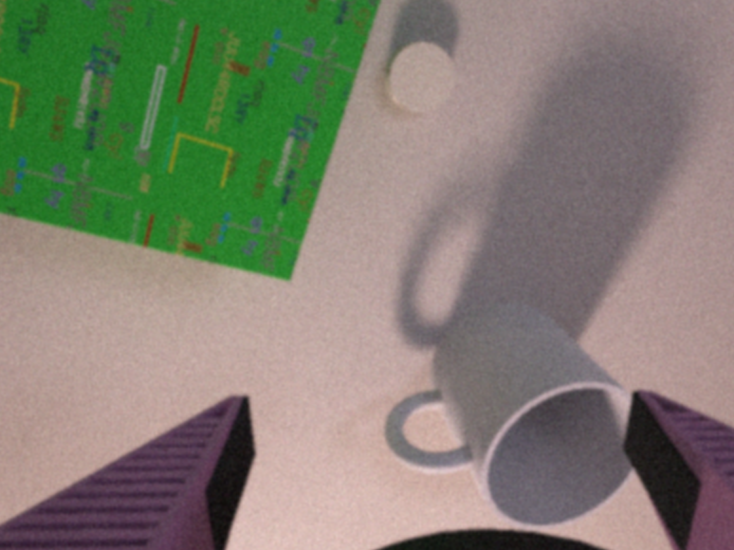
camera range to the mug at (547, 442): 0.33 m
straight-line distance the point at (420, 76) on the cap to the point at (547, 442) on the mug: 0.218 m
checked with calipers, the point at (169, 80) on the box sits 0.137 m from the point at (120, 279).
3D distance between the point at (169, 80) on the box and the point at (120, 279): 0.137 m
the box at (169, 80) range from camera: 0.171 m
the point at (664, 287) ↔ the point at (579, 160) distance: 0.108 m
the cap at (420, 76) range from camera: 0.257 m
